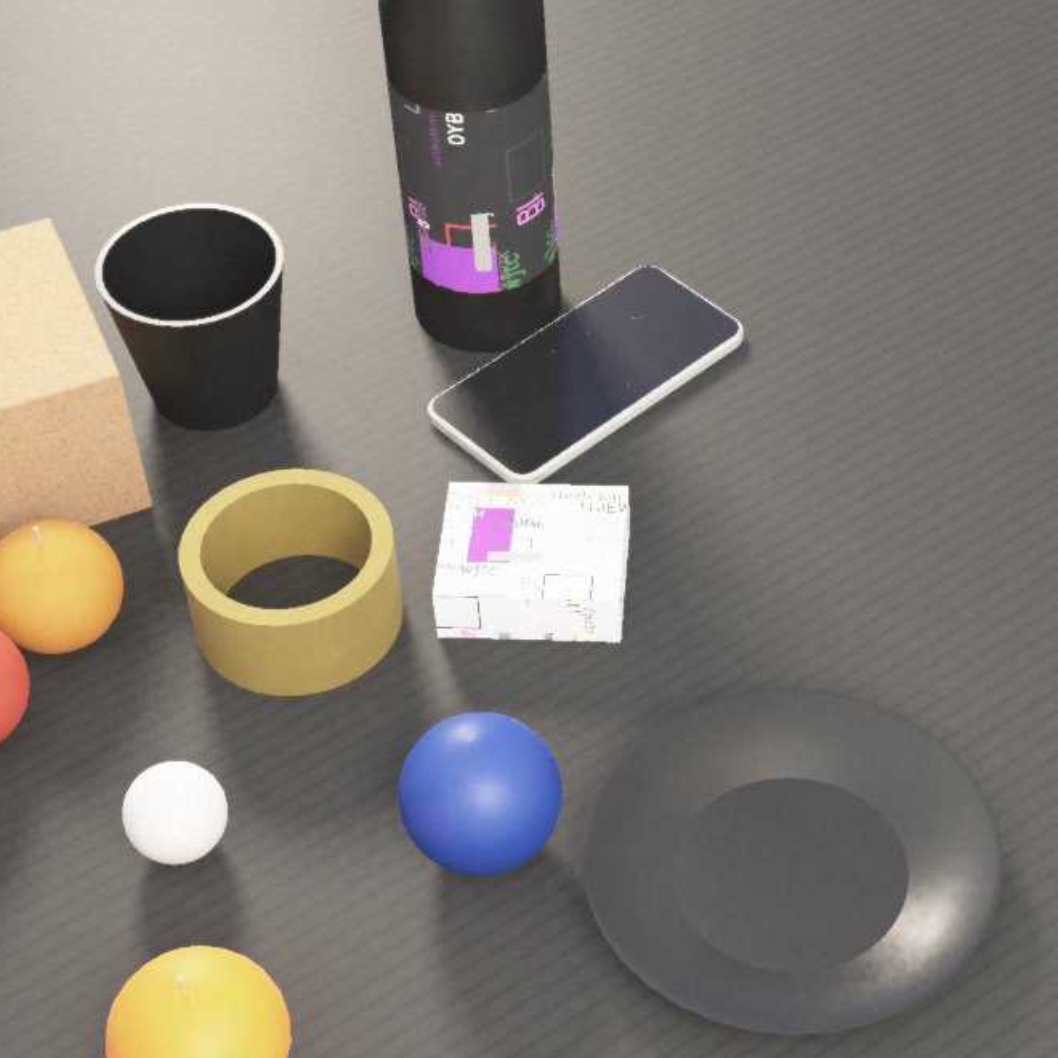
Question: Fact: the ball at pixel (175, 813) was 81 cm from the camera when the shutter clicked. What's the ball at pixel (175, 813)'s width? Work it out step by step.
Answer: Depth = 81.0 cm (your figure)
Endpoints: (122, 812), (226, 812)
Size in pixels = 226 − 122 = 104 px
Focal length ≈ 2400 px
Actual size = depth × size in pixels ÷ focal length = 81.0 × 104 ÷ 2400 = 3.5 cm
